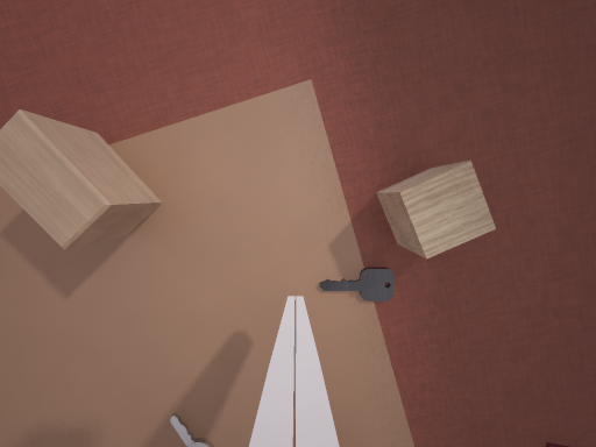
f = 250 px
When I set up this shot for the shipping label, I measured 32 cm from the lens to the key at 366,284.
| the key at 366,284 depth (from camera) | 32 cm |
